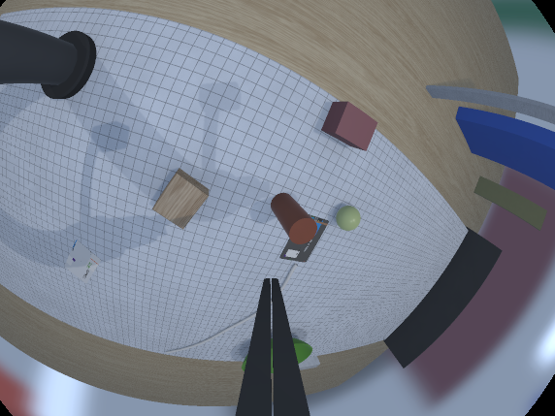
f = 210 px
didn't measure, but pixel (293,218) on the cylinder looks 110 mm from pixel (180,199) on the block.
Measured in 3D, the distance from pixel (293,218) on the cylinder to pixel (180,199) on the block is 129 mm.
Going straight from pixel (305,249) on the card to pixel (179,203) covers 213 mm.
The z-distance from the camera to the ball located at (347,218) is 295 mm.
